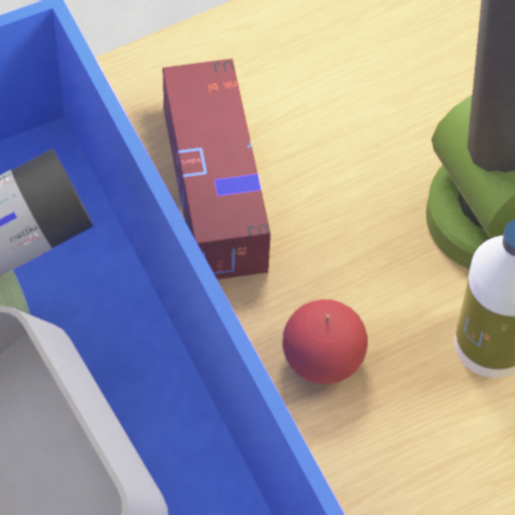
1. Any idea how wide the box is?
About 0.08m.
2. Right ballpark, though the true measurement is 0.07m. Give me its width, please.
0.07m.
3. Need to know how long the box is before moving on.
About 0.19m.
